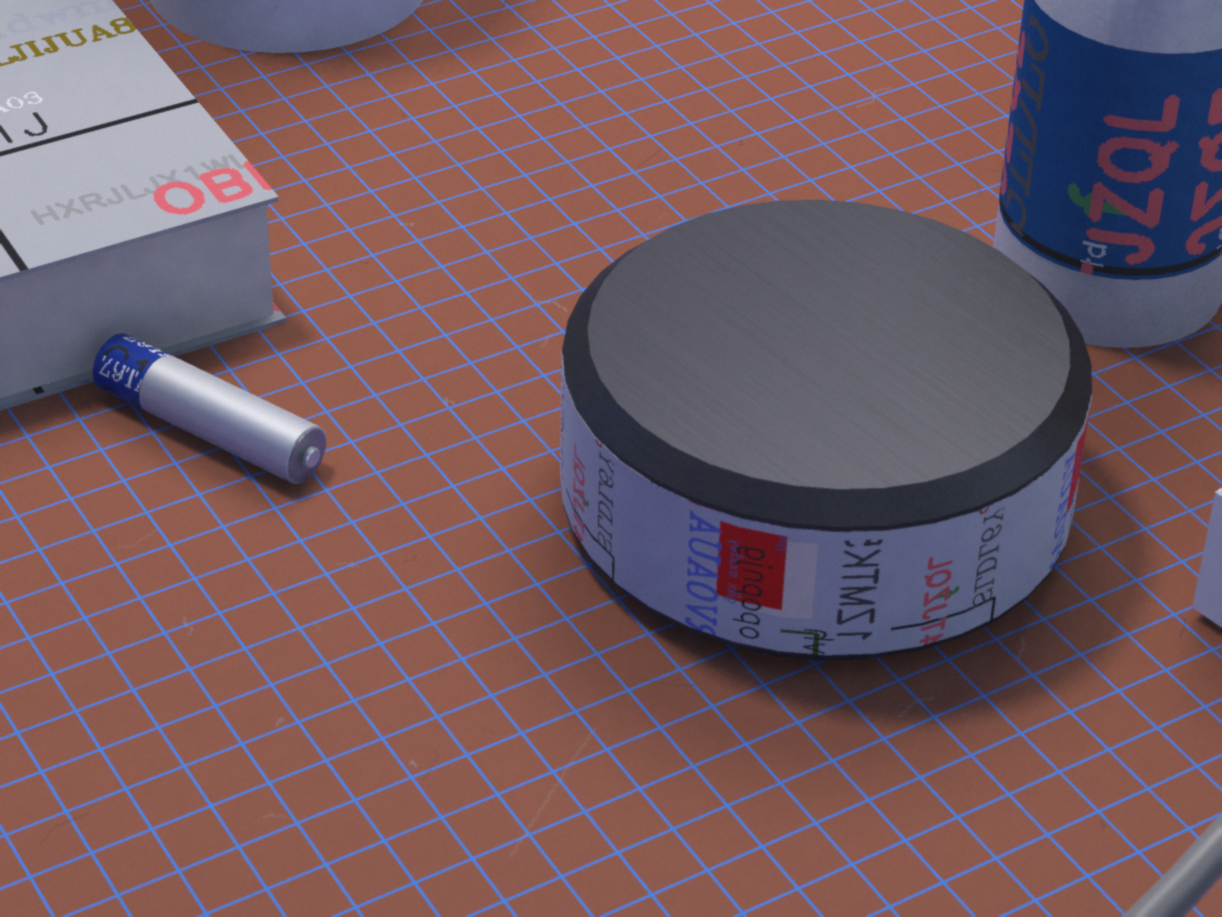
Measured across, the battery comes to 1 cm.
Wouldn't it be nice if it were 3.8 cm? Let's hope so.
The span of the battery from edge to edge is 1 cm.
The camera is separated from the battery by 48.6 cm.
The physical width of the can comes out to 8.2 cm.
